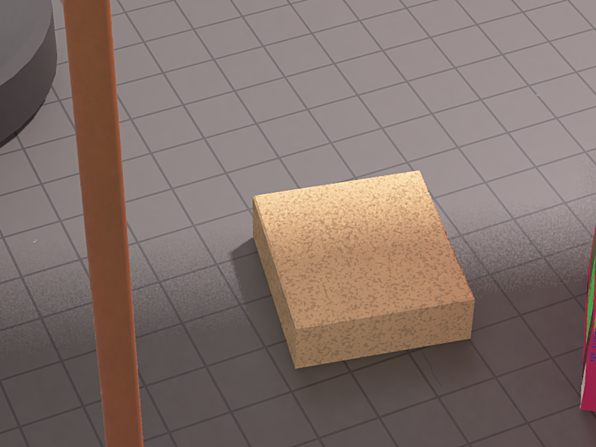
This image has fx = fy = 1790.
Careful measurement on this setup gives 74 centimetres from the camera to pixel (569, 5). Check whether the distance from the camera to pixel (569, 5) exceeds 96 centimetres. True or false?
false
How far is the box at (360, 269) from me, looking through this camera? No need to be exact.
around 60 centimetres
